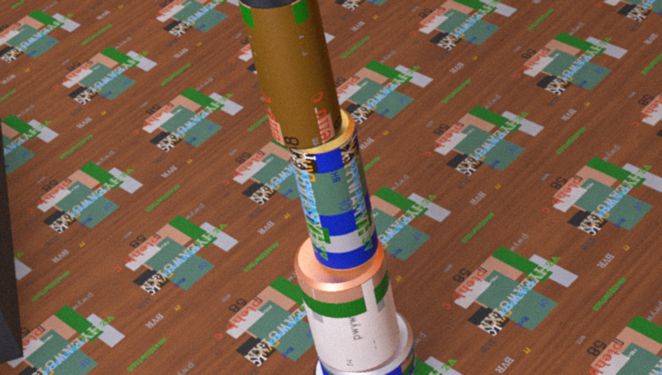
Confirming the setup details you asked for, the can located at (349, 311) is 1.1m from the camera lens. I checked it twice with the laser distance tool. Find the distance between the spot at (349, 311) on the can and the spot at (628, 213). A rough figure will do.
It comes to 0.39m.
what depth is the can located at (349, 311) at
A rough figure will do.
It's 1.1m, as stated.
